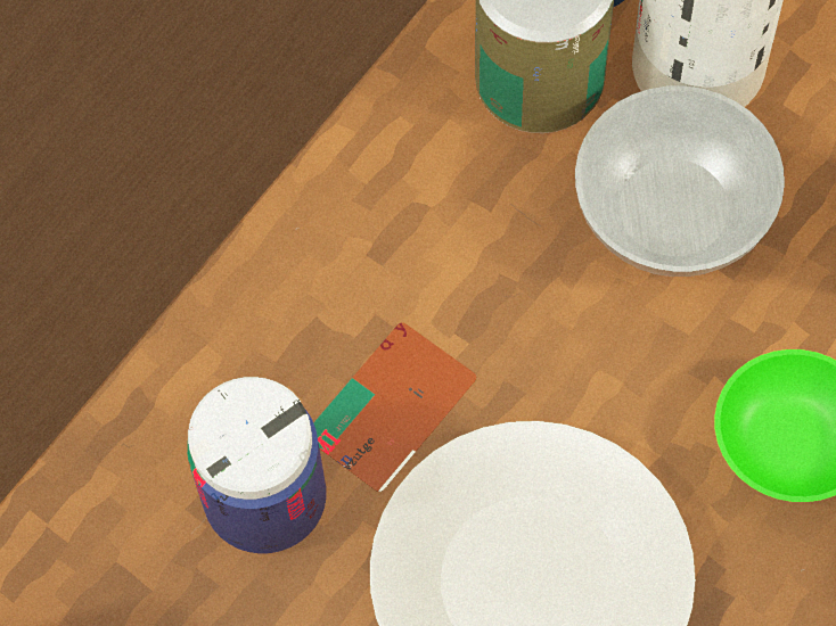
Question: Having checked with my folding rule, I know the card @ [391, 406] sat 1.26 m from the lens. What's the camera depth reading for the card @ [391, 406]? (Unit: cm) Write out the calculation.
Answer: Depth ≈ 126.0 cm (given)
Answer: 126.0 cm
